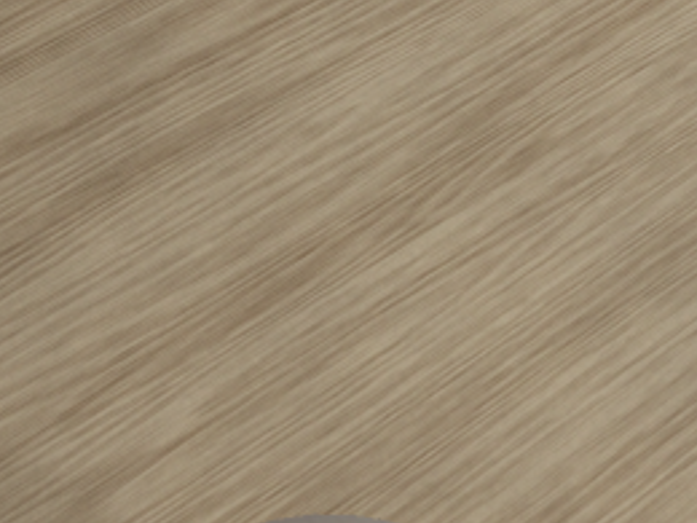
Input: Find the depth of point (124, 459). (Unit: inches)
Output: 12.8 inches.
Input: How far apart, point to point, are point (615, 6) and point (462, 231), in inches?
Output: 4.1 inches.
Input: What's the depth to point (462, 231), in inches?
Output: 14.2 inches.
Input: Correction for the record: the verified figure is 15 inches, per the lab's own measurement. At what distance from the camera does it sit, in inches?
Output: 15 inches.
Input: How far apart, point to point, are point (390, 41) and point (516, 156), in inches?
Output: 2.7 inches.
